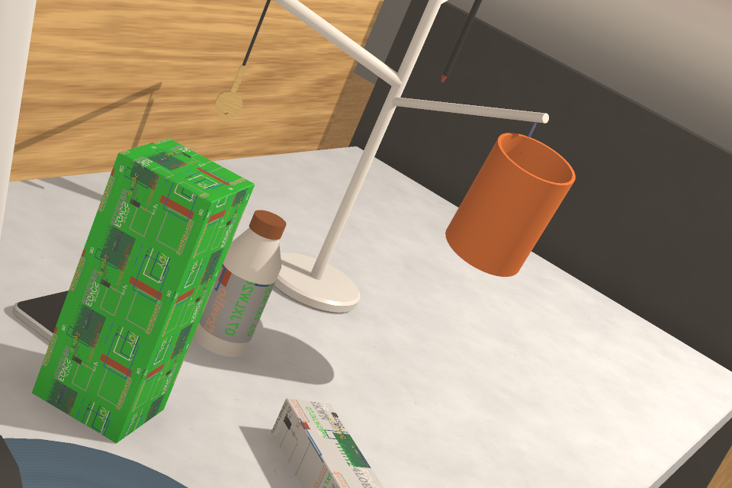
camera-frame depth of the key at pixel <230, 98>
1.253 m.
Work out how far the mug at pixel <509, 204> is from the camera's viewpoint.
1.092 m.
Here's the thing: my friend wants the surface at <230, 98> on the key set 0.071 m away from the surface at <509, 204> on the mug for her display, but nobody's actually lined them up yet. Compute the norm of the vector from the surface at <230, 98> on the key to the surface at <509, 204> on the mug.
0.321 m.
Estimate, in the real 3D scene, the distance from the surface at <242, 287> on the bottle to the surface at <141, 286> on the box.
0.209 m.
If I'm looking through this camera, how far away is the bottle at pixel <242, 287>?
1.109 m.
